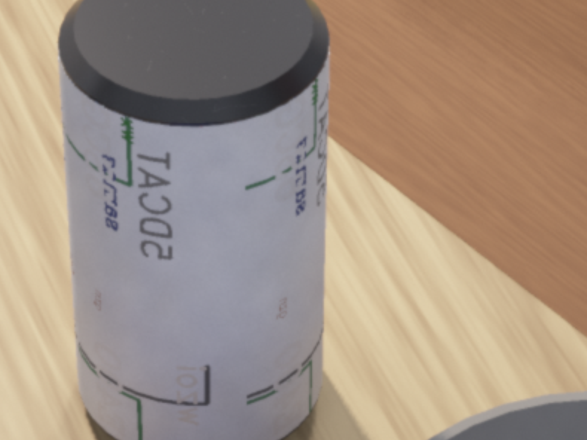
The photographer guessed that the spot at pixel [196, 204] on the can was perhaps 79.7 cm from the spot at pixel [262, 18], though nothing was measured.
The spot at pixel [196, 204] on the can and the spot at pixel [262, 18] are 4.8 cm apart.
